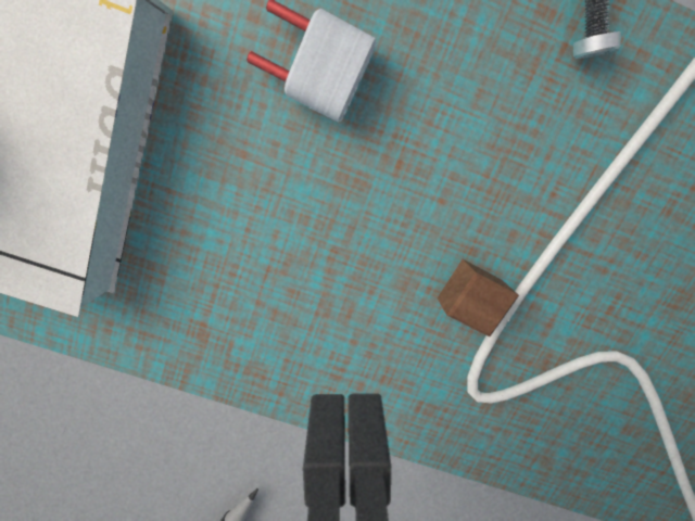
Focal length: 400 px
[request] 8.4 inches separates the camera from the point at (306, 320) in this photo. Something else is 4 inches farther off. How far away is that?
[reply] 12.4 inches.
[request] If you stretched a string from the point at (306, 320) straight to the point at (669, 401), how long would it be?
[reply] 8.3 inches.
